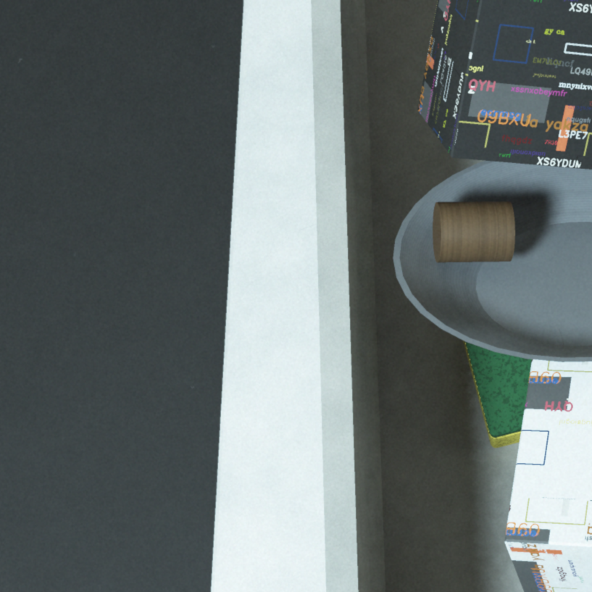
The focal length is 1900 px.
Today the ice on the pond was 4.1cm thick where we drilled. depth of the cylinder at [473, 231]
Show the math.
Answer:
Real span ≈ 3.7 cm
Opposite edges: (432, 231), (514, 231)
Span in pixels = 514 − 432 = 82 px
Distance = focal length × real span / span in pixels = 1900 × 3.7 / 82 = 85.7 cm
